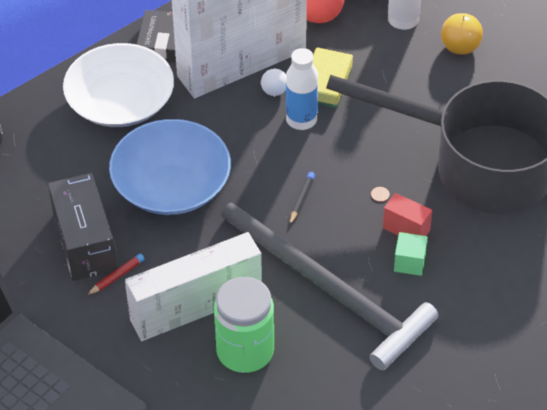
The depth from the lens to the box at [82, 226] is 2.24 m.
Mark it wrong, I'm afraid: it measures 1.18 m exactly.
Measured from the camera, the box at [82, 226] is 1.18 m away.
